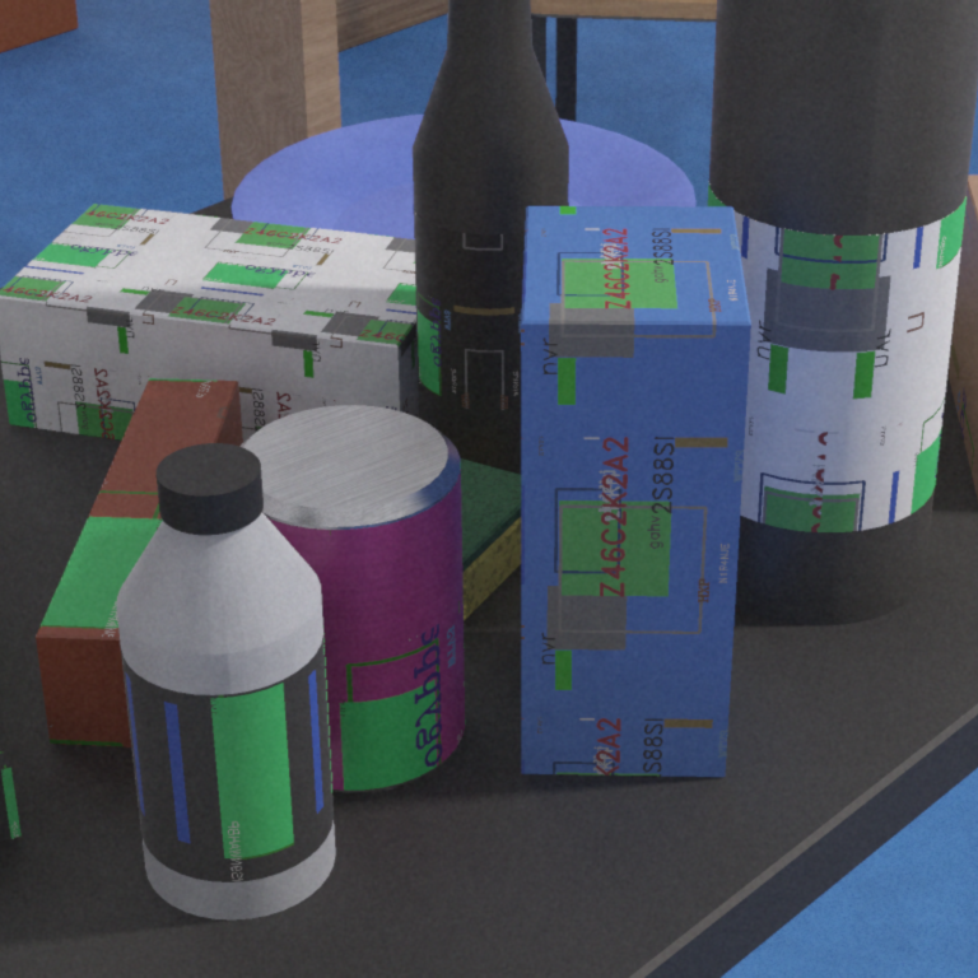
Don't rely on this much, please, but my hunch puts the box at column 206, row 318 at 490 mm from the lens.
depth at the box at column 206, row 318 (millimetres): 905
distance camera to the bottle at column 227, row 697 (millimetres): 644
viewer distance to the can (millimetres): 692
